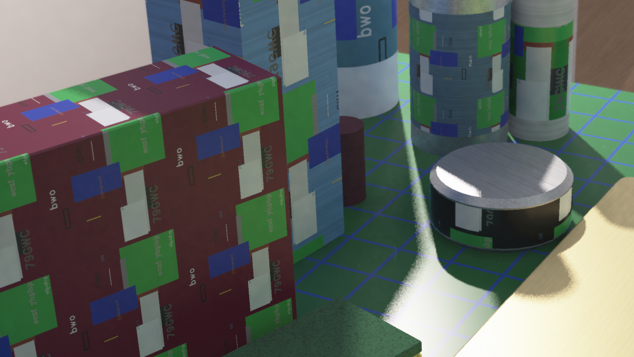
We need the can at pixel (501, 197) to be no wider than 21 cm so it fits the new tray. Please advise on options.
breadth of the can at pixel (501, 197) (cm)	8
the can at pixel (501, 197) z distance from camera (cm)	73
